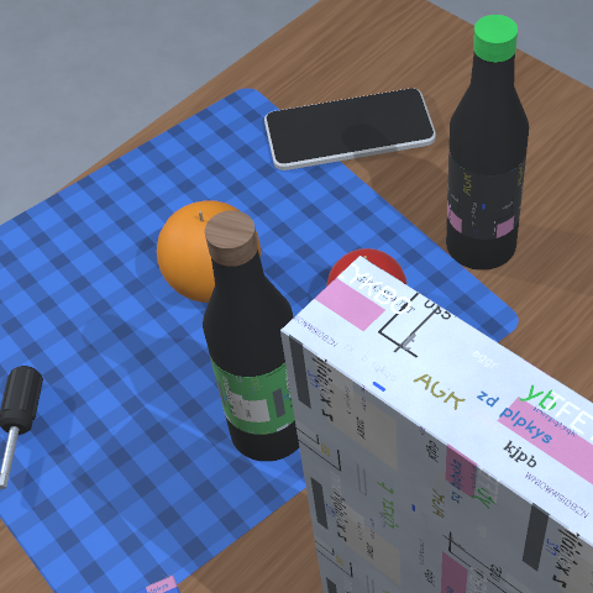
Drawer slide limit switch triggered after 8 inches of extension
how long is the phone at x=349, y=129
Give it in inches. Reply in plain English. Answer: That's around 5.8 inches.
